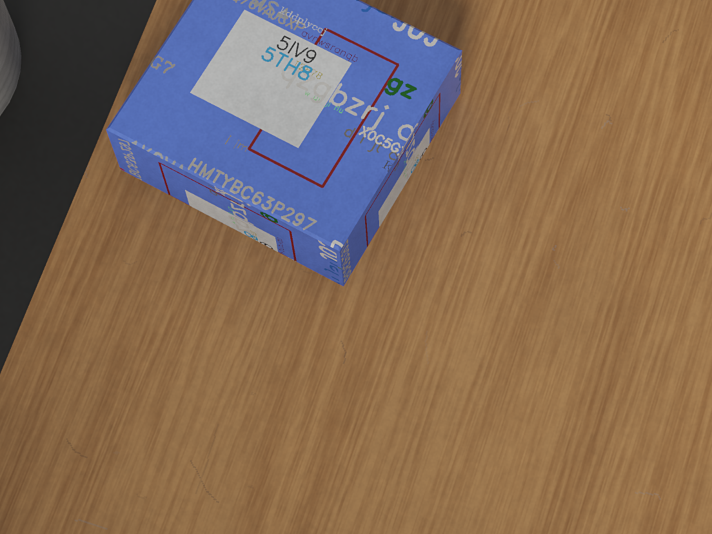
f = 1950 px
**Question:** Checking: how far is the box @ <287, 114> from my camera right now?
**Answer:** 53.9cm

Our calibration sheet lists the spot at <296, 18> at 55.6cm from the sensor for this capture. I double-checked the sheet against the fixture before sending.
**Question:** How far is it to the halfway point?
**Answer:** 27.8cm

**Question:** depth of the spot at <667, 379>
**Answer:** 54.5cm

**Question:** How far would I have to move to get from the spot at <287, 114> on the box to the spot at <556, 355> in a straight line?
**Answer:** 10.2cm

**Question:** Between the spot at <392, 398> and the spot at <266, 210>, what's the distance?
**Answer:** 6.4cm

